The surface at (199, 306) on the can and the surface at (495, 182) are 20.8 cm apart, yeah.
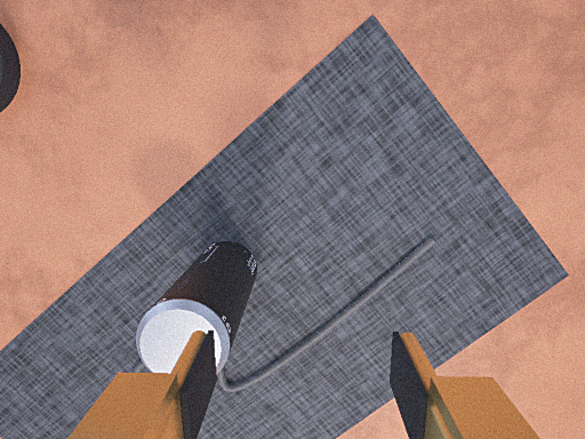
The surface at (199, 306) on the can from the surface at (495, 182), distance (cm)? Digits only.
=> 20.8
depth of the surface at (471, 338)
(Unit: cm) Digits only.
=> 26.8
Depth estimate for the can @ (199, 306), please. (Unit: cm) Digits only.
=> 15.6
